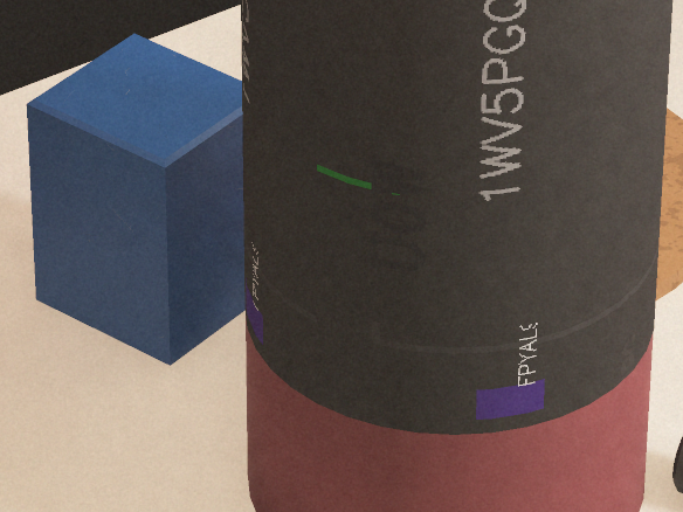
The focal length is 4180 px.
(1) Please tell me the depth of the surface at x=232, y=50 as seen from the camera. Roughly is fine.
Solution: roughly 0.92 m
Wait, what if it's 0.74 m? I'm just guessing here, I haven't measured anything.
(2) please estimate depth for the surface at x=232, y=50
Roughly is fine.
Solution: roughly 0.92 m
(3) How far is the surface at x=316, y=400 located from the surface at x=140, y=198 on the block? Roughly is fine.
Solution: roughly 0.07 m
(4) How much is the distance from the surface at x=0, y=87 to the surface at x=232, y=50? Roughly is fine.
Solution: roughly 0.41 m
